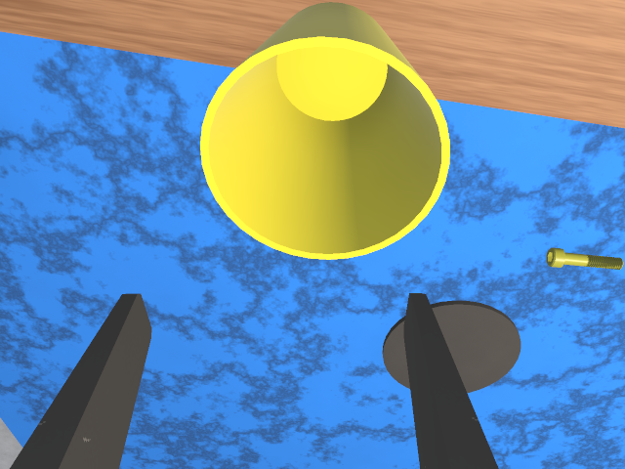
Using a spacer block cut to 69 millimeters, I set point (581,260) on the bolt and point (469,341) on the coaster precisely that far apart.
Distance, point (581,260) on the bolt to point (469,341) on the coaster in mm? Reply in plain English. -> That's given as 69 millimeters.
